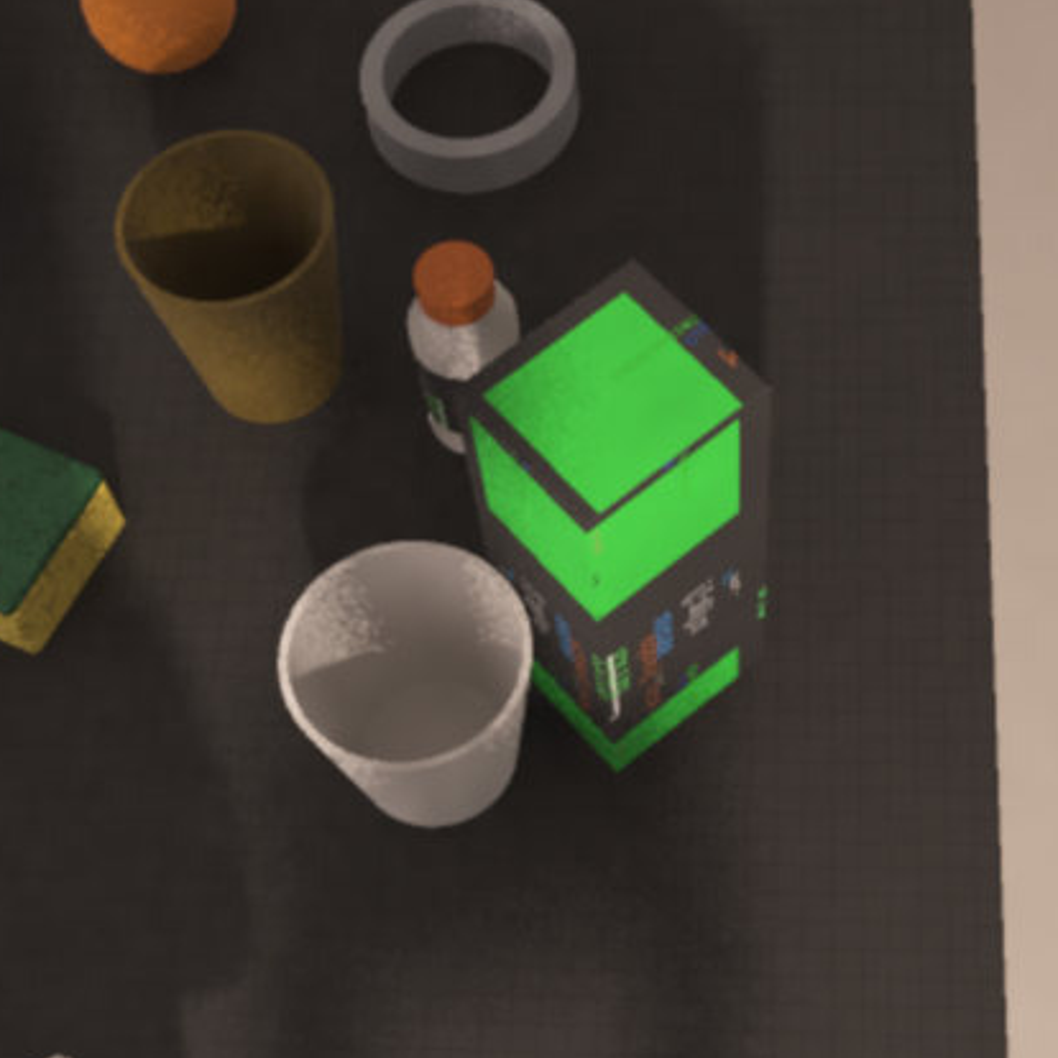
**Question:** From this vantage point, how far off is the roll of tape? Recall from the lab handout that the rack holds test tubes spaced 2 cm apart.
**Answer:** Approximately 95 cm

